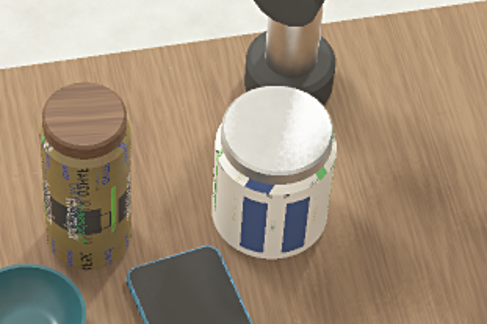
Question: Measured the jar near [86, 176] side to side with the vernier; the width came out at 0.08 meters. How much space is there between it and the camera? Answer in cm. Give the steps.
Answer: Real span = 8.0 cm (given)
Edges: (43, 178), (130, 173)
Span in the image = sqrt((130 - 43)^2 + (178 - 173)^2) = 87 px
Focal length: about 1990 px
Depth = focal length * real span / span in the image = 1990 * 8.0 / 87 = 183.0 cm
